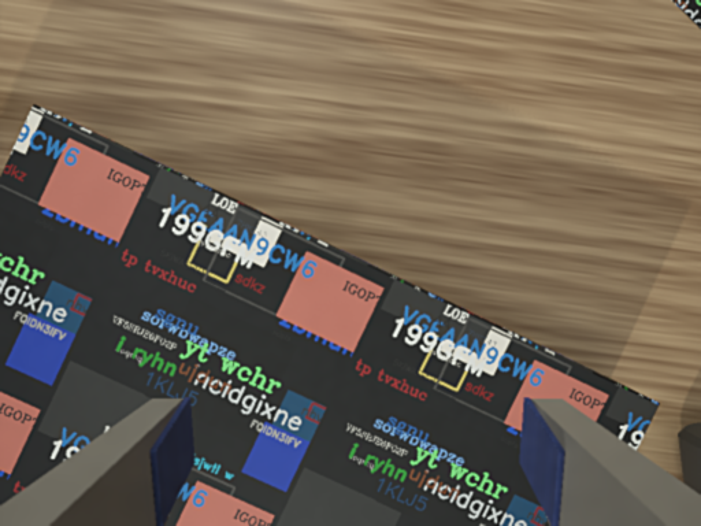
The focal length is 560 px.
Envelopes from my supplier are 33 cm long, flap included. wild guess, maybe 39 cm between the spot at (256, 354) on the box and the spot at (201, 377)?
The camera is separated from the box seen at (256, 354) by 19 cm.
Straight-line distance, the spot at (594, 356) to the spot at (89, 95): 22 cm.
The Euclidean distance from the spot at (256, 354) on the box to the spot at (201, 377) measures 2 cm.
